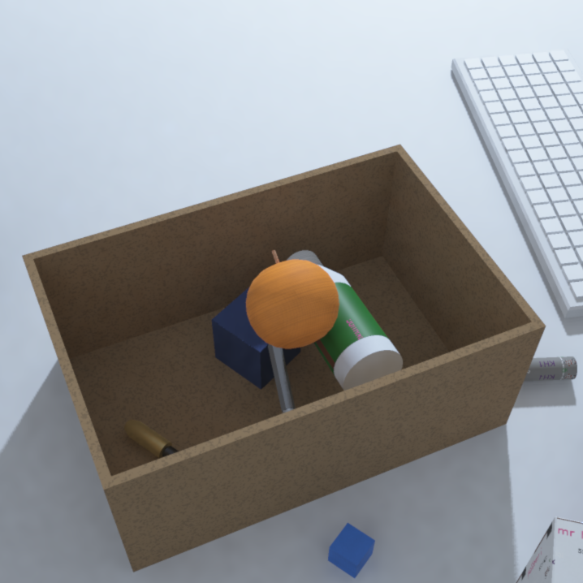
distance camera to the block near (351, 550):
56.2 cm
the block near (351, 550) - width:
2.5 cm
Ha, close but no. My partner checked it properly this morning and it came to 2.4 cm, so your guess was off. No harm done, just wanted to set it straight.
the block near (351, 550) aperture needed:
2.4 cm
